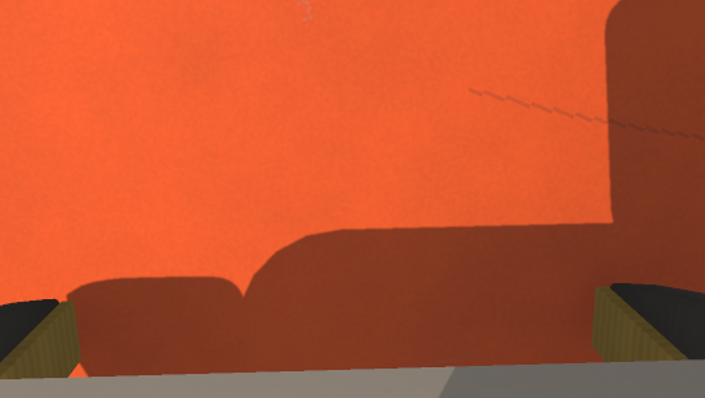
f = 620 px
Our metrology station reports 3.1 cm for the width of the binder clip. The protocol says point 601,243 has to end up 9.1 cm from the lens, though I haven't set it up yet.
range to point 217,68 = 10 cm
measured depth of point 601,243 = 10.9 cm
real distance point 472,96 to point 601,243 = 3.4 cm
